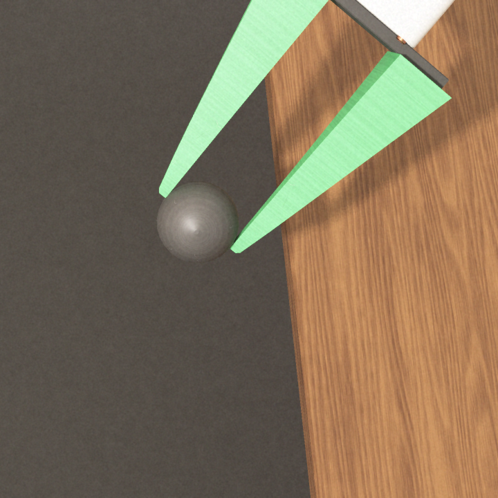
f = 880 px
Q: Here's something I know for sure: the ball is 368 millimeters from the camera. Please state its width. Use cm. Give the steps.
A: Depth = 36.8 cm (your figure)
Edge pixels: (157, 222), (238, 222)
Size in the image = 238 − 157 = 81 px
True size = depth × size in the image ÷ focal length = 36.8 × 81 ÷ 880 = 3.4 cm
